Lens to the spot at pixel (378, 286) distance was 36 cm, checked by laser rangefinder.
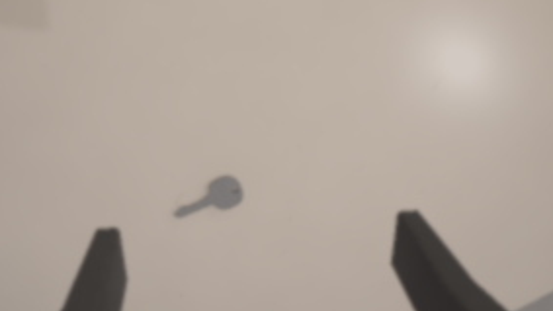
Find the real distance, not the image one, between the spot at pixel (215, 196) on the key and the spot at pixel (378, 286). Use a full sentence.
From the spot at pixel (215, 196) on the key to the spot at pixel (378, 286) it is 13 cm.
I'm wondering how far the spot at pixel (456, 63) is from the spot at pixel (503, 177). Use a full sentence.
The straight-line distance between the spot at pixel (503, 177) and the spot at pixel (456, 63) is 8.6 cm.
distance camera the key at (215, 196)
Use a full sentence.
The camera is separated from the key at (215, 196) by 31.8 cm.
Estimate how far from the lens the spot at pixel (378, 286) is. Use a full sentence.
Measured from the camera, the spot at pixel (378, 286) is 36 cm away.
